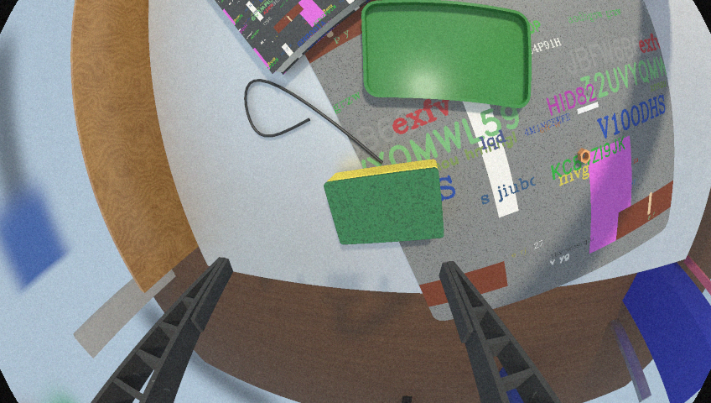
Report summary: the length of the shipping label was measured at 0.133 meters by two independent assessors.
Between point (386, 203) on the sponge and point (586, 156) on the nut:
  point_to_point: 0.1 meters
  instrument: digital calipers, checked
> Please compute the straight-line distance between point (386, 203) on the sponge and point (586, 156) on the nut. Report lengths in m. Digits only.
0.1
